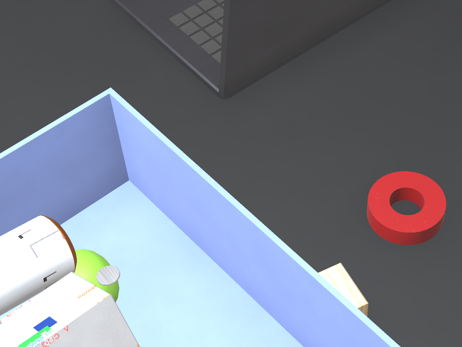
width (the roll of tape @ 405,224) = 7 cm
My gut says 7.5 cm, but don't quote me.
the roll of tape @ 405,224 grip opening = 7 cm
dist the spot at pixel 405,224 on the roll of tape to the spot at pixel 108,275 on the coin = 26.6 cm
